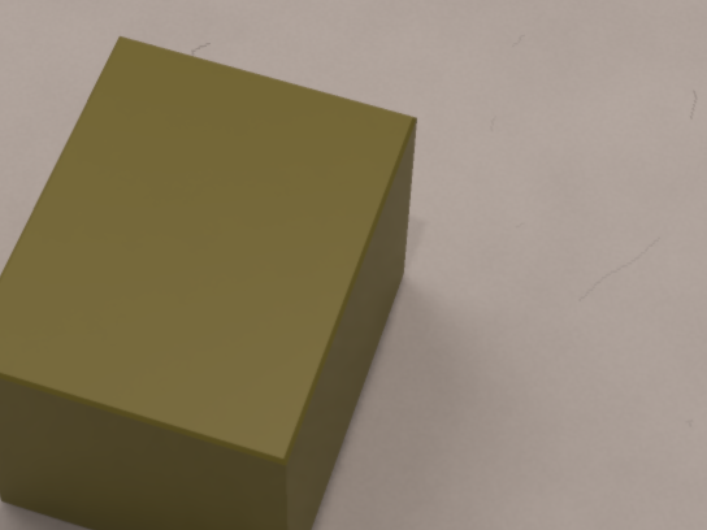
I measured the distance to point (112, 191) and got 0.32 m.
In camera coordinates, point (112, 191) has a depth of 0.32 m.
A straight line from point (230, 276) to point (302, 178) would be 0.02 m long.
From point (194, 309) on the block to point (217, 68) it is 0.05 m.
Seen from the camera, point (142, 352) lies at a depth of 0.3 m.
